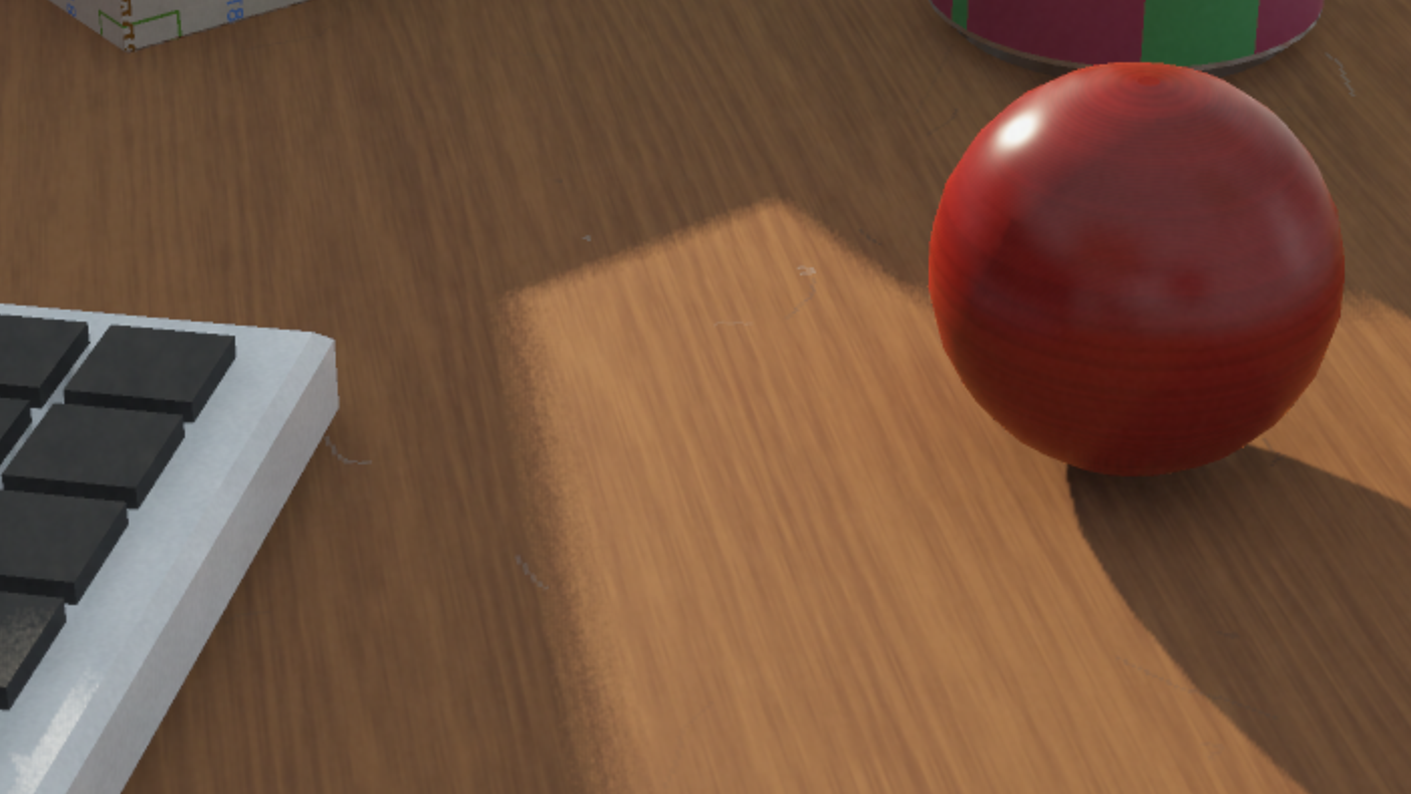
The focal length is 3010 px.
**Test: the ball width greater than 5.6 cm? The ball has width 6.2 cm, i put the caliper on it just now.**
yes

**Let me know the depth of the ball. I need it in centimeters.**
about 43.5 cm

